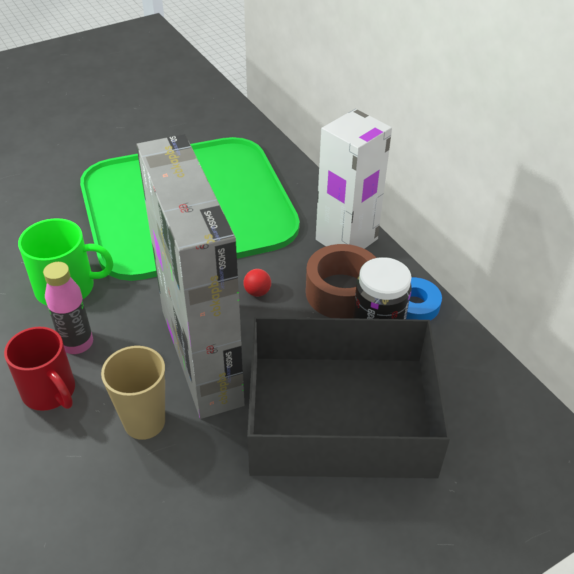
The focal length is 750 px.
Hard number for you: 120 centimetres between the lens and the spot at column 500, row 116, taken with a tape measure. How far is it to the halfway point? 60 centimetres
